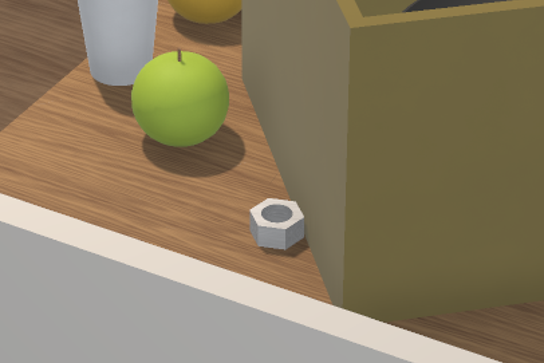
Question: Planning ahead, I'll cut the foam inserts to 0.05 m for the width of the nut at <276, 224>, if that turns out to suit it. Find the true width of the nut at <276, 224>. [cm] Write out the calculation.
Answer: Depth ≈ 147.9 cm
Edge pixels: (249, 223), (303, 223)
Size in pixels = 303 − 249 = 54 px
Focal length ≈ 2250 px
Actual size = depth × size in pixels / focal length = 147.9 × 54 / 2250 = 3.5 cm
